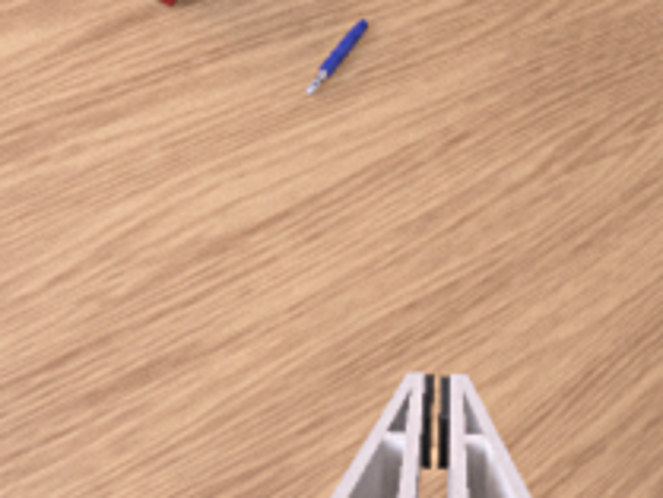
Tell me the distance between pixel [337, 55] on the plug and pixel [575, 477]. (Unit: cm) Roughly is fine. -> Approx. 22 cm
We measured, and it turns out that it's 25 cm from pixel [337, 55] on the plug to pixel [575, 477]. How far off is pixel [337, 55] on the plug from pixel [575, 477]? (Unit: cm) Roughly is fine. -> 25 cm
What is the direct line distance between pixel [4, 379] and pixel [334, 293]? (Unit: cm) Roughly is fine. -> Approx. 16 cm
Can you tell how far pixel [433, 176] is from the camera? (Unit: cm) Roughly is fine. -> Approx. 39 cm
